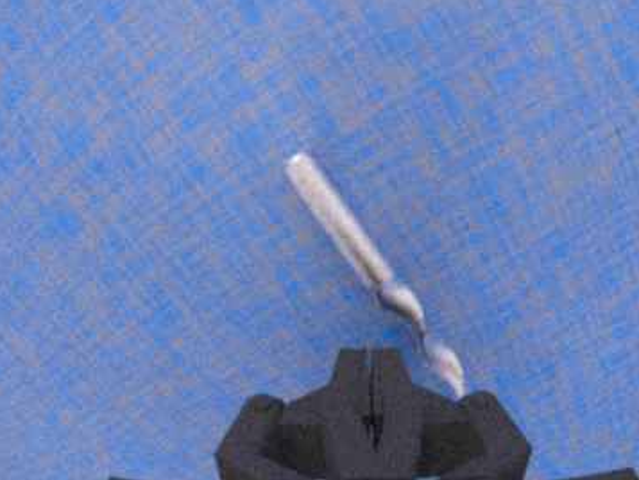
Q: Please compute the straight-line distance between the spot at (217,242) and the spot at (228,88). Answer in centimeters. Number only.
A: 3.6
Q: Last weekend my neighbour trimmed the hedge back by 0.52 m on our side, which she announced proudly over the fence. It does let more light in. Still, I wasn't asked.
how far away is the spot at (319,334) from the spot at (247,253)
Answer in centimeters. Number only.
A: 2.8
